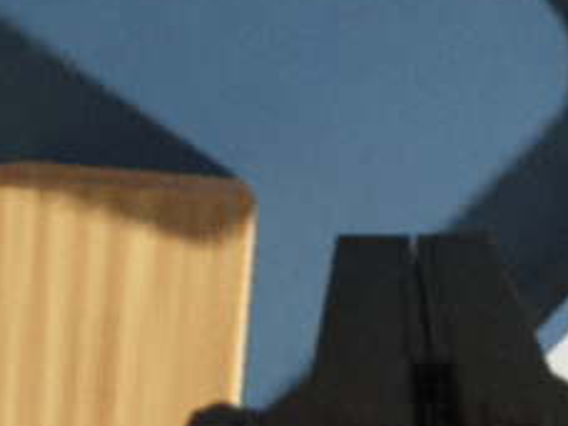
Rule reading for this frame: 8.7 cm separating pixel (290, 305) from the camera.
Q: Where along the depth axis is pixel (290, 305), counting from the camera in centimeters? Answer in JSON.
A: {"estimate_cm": 8.7}
